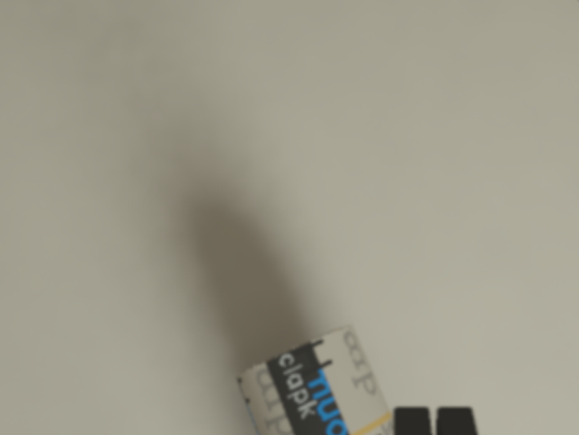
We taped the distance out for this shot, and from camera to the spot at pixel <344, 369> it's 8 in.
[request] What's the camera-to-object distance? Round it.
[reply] 8 in
